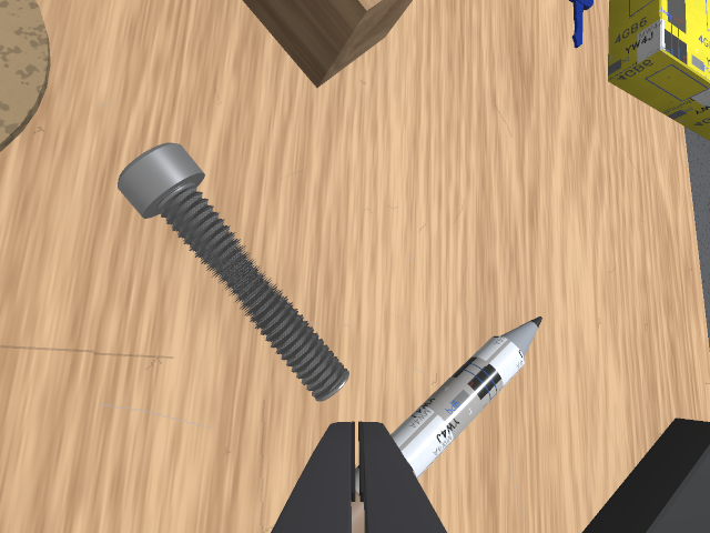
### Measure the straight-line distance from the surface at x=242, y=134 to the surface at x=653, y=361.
9.9 in

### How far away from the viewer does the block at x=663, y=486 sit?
8.4 in

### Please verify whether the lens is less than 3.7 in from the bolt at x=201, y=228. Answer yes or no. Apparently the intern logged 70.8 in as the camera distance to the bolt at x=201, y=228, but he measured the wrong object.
no

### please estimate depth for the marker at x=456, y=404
6.9 in

